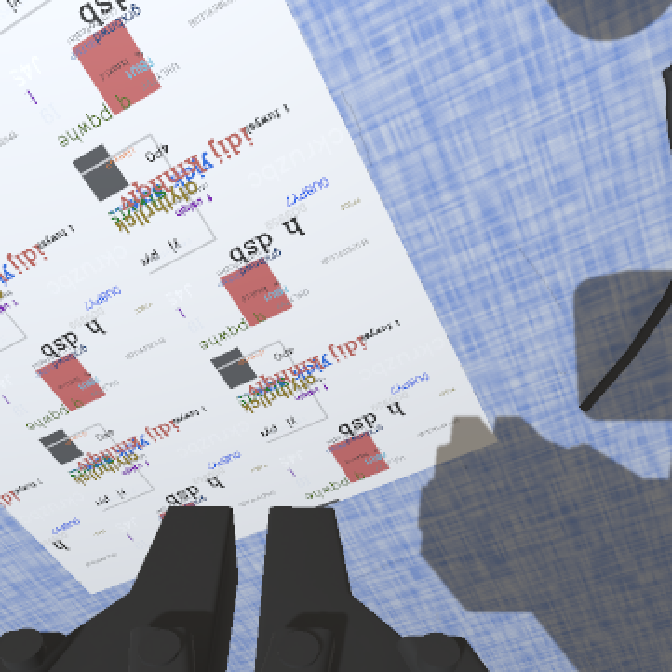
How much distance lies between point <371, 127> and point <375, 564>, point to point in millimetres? 199mm
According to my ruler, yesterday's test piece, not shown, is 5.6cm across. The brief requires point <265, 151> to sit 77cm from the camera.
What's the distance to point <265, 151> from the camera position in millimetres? 245mm
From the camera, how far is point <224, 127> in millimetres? 241mm
